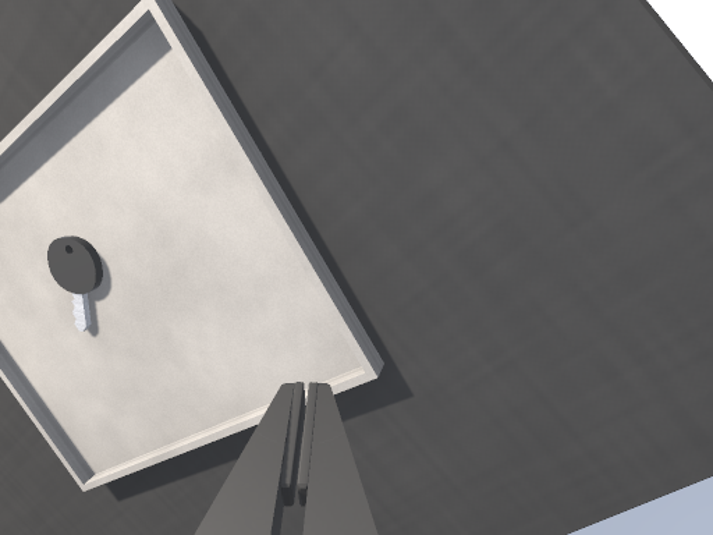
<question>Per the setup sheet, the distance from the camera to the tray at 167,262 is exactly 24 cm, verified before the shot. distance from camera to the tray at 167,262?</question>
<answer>24 cm</answer>
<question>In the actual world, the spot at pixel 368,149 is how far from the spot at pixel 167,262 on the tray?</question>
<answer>12.3 cm</answer>
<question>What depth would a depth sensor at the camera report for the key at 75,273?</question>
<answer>25.4 cm</answer>
